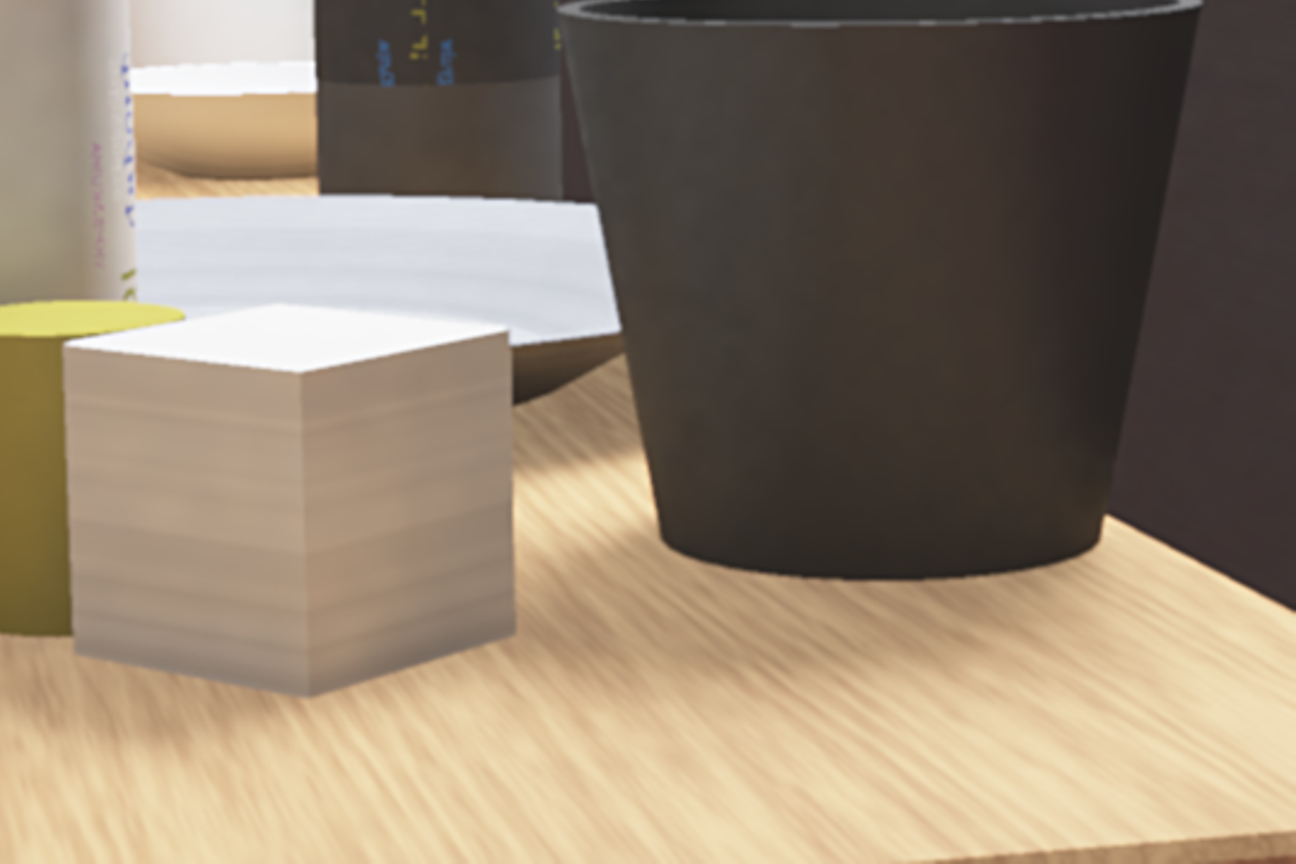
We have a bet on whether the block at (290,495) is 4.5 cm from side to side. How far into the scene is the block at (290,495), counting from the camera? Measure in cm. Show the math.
True size ≈ 5.6 cm
Opposite edges: (69, 506), (513, 497)
Apparent size = sqrt((513 - 69)^2 + (506 - 497)^2) = 444 px
Focal length ≈ 3600 px
Distance = focal length * true size / apparent size = 3600 * 5.6 / 444 = 45.4 cm
